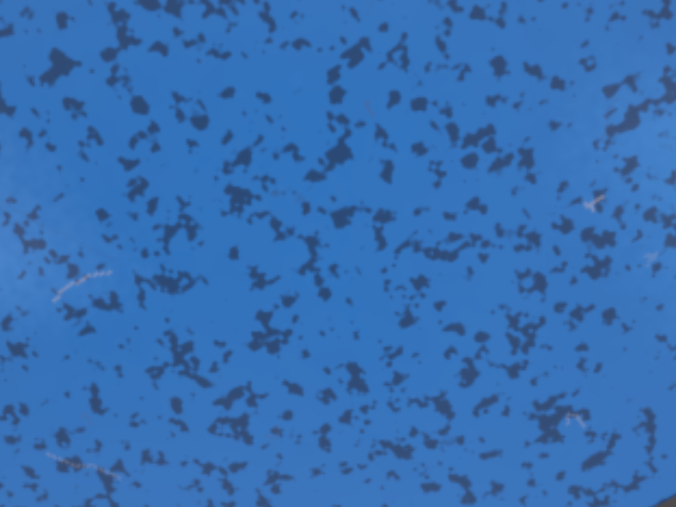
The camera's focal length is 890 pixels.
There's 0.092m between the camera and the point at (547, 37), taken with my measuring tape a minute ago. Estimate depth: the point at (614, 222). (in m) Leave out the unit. 0.098
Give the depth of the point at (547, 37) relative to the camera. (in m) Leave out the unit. 0.092
